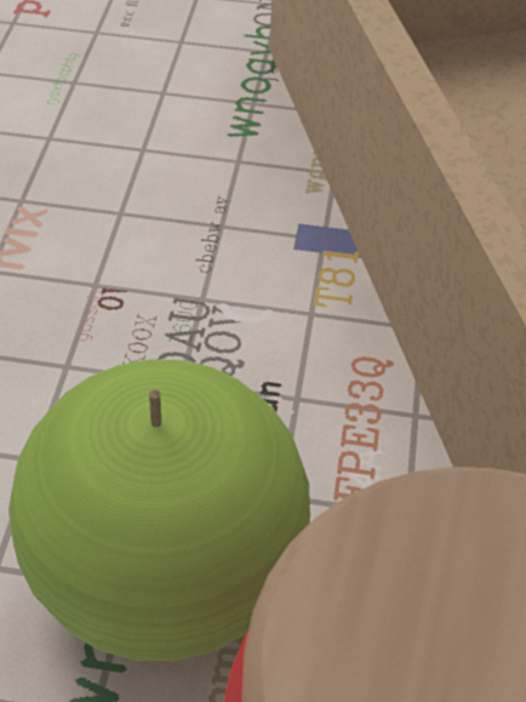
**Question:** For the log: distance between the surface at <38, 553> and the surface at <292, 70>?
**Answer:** about 247 mm

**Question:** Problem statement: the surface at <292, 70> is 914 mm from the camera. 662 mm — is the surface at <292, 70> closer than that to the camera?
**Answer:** nope

